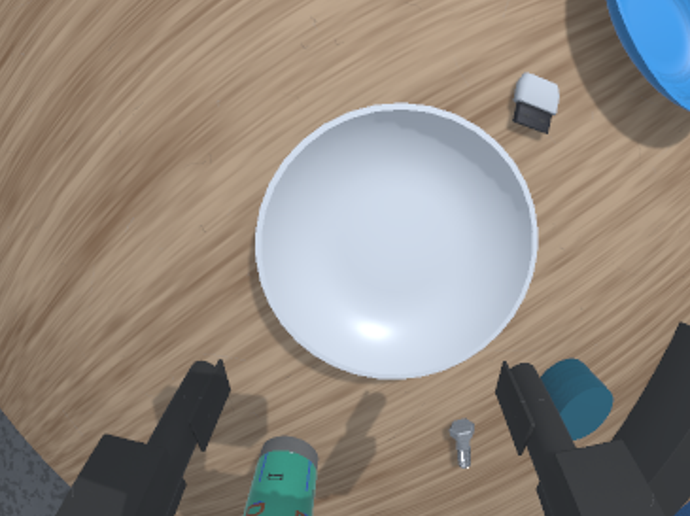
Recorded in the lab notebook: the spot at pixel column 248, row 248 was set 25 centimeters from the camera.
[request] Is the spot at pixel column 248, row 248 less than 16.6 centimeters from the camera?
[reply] no
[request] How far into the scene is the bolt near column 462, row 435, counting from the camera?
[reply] approximately 26.7 centimeters
